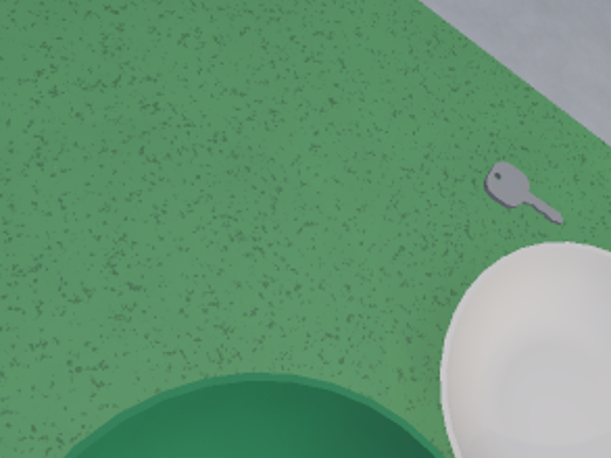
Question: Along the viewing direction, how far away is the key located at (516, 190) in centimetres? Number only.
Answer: 42.9

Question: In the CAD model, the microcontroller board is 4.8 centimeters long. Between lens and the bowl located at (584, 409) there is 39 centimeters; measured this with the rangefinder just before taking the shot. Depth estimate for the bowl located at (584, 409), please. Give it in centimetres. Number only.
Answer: 39

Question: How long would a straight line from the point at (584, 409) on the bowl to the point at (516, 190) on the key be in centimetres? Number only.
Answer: 11.8

